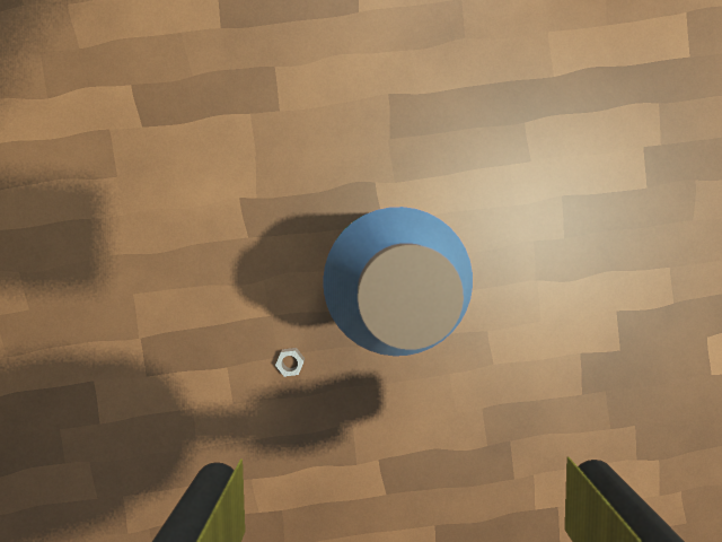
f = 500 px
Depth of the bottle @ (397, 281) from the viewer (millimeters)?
140 millimetres.
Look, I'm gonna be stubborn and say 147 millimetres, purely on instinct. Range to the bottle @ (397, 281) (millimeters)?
140 millimetres.
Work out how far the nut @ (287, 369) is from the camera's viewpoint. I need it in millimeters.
260 millimetres.
